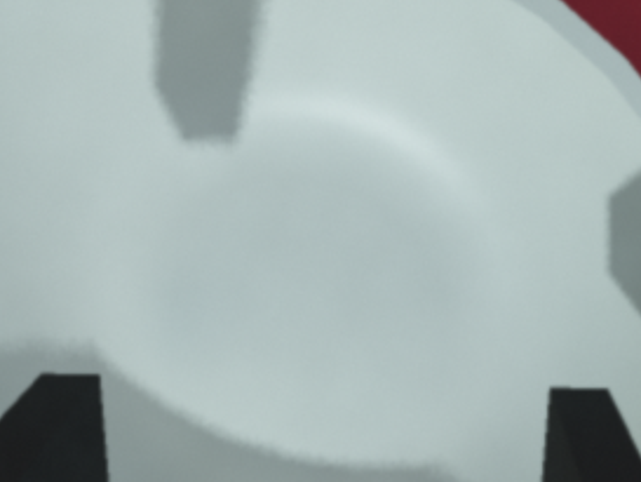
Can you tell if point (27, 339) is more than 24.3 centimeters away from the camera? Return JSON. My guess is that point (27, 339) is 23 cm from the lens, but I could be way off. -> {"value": false}
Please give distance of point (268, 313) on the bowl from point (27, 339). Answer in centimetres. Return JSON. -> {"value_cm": 4.1}
